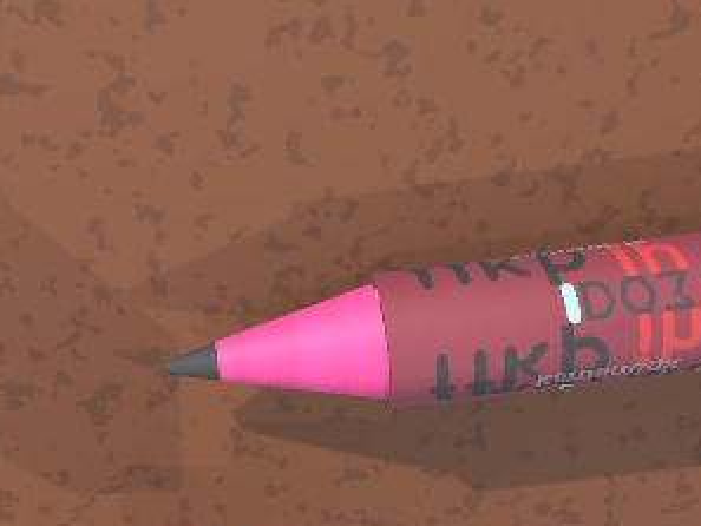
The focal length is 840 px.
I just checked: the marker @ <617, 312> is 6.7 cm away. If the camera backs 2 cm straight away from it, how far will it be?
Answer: 8.7 cm
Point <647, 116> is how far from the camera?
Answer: roughly 7.1 cm
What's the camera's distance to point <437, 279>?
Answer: roughly 6.8 cm
